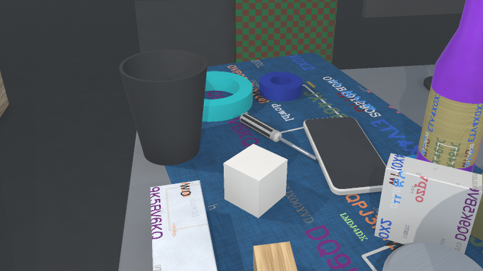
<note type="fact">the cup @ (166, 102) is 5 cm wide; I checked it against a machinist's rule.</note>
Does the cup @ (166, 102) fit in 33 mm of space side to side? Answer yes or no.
no
